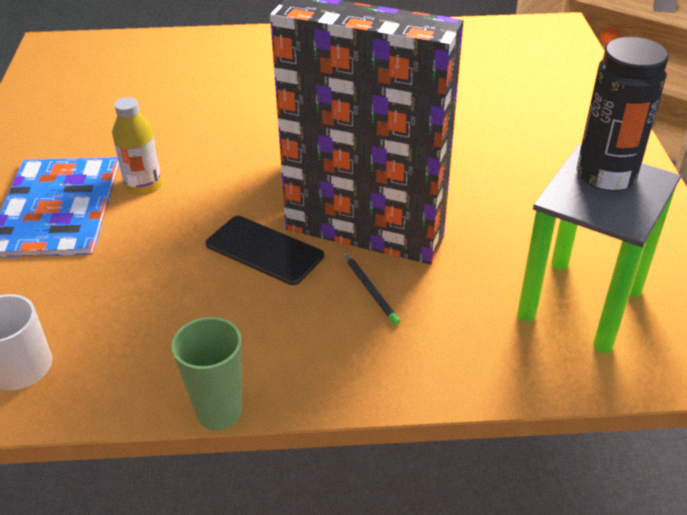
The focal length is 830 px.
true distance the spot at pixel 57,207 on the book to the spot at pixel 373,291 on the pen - 46cm.
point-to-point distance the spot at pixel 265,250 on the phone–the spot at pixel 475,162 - 35cm.
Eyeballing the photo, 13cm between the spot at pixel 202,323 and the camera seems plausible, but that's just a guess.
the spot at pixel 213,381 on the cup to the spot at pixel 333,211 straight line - 33cm.
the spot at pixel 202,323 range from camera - 83cm.
